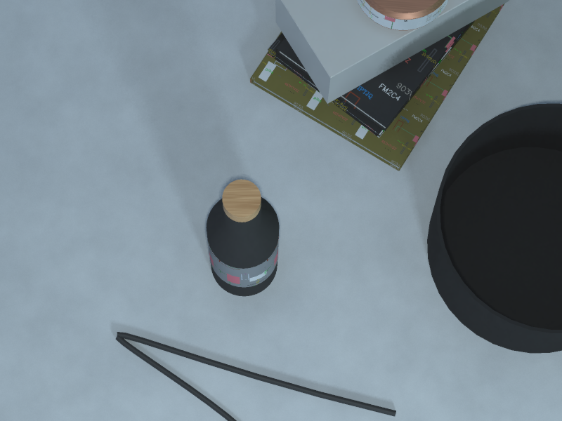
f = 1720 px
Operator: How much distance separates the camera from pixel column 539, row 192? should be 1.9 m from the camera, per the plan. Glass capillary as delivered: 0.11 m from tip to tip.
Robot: I'd say 1.56 m.
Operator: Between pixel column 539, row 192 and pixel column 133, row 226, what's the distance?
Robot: Roughly 0.37 m in a straight line.
